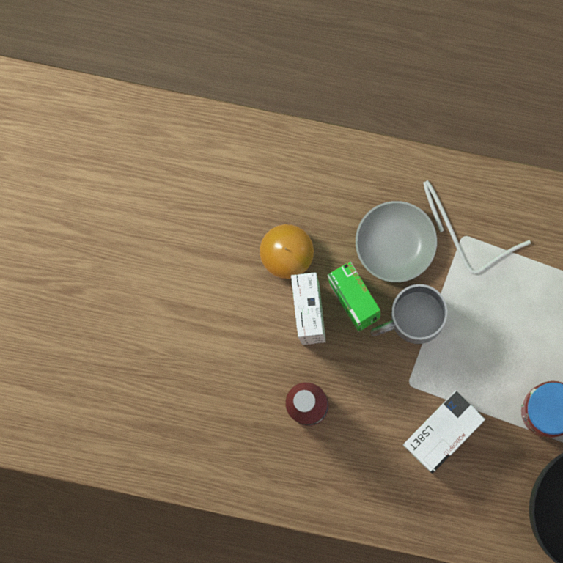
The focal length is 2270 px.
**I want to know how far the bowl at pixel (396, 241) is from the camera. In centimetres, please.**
341

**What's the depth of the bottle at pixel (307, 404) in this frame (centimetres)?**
316

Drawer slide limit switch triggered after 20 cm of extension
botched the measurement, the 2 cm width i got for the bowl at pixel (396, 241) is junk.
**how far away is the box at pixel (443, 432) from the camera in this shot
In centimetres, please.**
331

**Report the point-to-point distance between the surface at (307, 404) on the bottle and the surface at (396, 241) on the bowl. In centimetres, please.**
36

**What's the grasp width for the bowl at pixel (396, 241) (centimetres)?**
12

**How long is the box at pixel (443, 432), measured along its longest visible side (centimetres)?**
11

